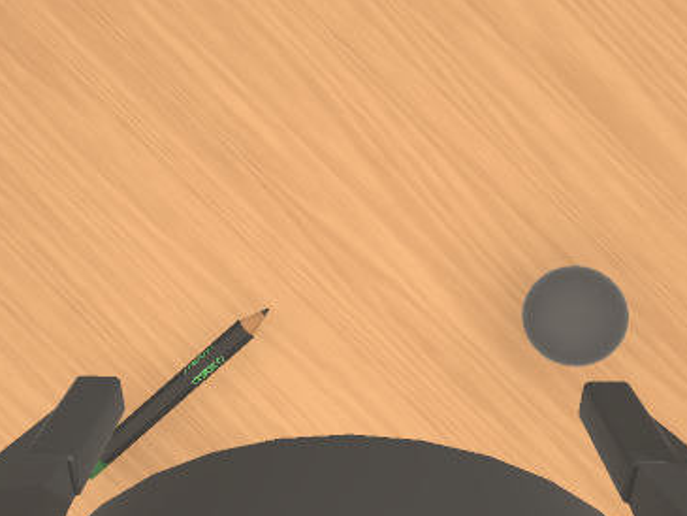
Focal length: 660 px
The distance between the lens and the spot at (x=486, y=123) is 28.5 cm.
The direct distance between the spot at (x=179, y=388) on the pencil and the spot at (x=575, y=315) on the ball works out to 15.9 cm.
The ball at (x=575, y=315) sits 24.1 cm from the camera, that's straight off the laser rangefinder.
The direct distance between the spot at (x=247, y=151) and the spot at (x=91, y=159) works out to 6.8 cm.
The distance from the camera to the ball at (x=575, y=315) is 24.1 cm.
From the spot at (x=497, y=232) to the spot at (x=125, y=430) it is 17.7 cm.
